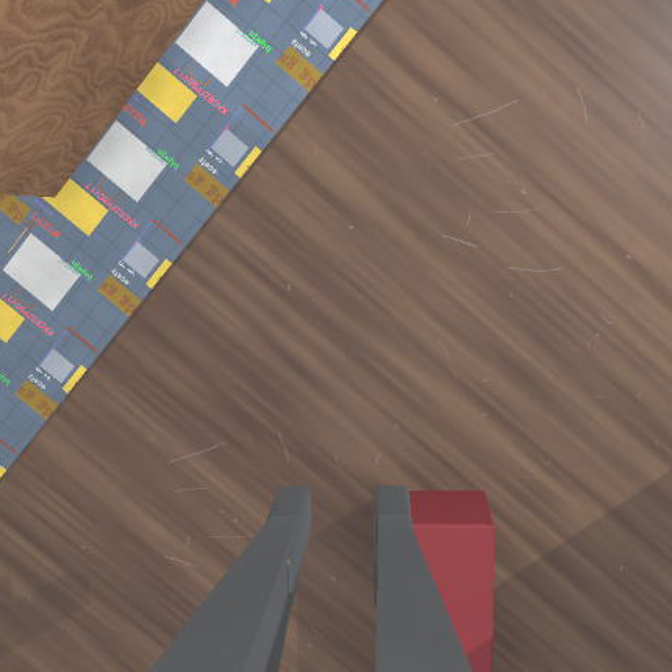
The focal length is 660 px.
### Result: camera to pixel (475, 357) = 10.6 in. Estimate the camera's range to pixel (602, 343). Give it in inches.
10.4 in

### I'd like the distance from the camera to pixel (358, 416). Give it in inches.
11 in

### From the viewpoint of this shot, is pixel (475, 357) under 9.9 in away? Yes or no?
no

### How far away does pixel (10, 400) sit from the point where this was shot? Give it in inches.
46.7 in

